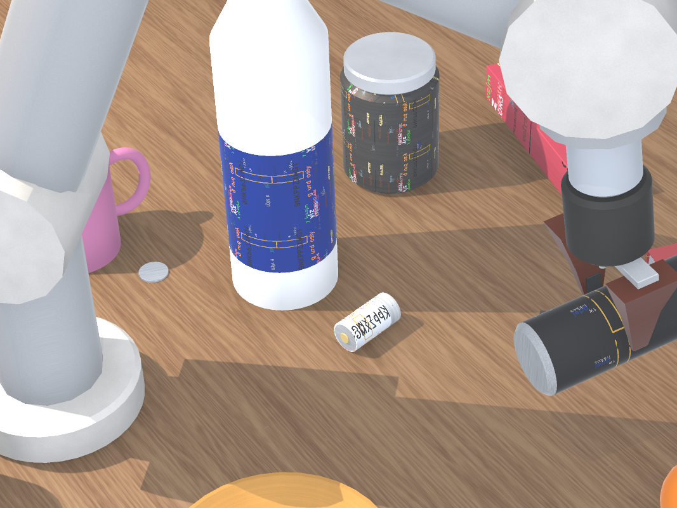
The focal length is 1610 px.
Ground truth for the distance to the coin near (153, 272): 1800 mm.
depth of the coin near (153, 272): 1800 mm.
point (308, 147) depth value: 1622 mm.
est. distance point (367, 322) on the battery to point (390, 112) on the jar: 268 mm.
